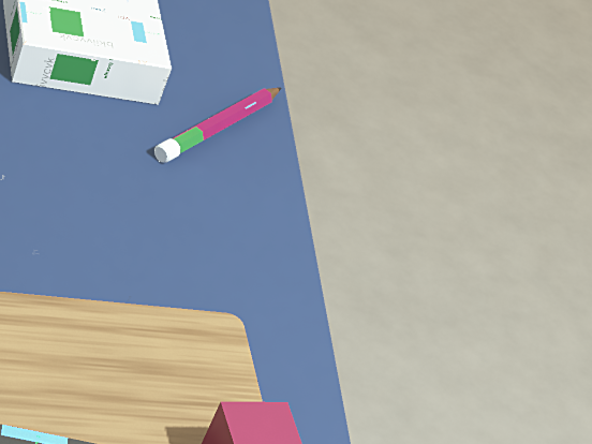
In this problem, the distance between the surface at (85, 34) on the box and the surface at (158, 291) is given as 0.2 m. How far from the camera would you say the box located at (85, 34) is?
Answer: about 1.152 m
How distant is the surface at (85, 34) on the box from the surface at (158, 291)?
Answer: 0.2 m
